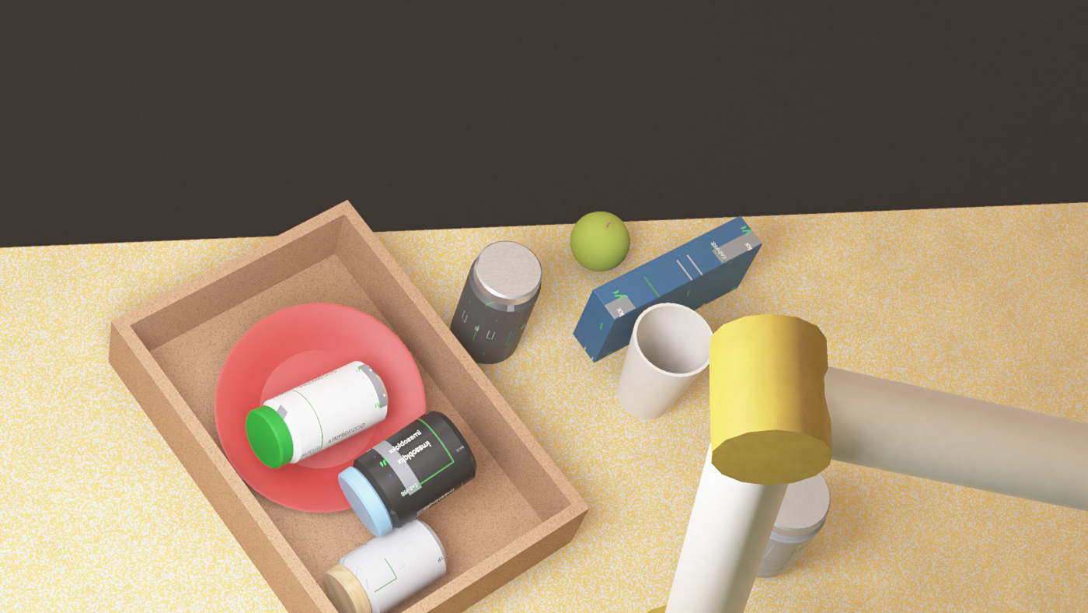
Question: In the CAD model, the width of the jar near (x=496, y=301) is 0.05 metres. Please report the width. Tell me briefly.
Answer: The width across the jar near (x=496, y=301) works out to 0.05 metres.

